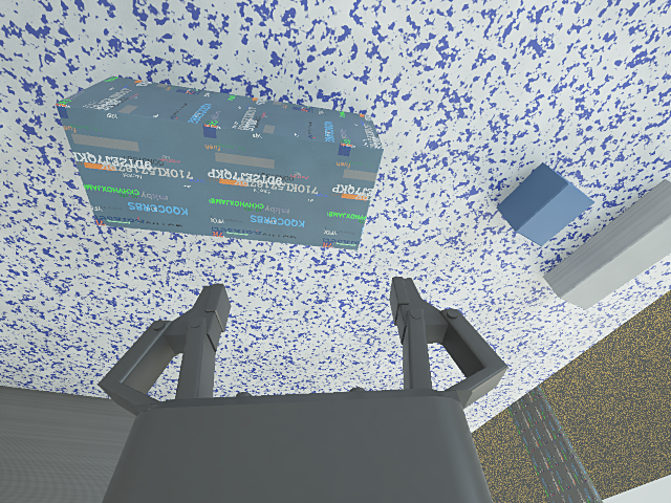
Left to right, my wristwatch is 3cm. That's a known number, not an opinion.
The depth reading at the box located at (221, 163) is 20.4cm.
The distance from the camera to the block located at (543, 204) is 26.8cm.
